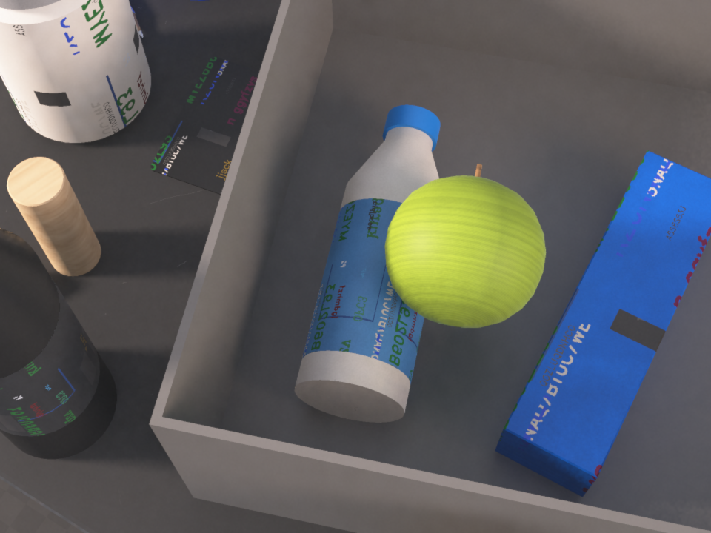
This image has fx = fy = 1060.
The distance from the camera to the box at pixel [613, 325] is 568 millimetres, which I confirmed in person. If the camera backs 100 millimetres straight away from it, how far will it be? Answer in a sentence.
It works out to 668 millimetres.
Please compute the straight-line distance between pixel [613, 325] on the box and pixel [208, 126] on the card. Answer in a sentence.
I get 283 millimetres.
